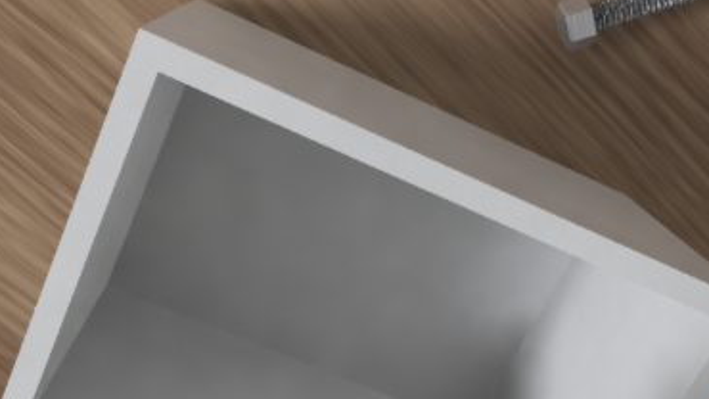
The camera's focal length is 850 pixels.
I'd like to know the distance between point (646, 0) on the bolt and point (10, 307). 21.2 cm.
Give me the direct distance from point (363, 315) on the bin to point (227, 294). 4.4 cm.
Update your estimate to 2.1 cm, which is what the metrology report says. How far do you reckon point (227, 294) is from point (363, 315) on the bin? 2.1 cm.
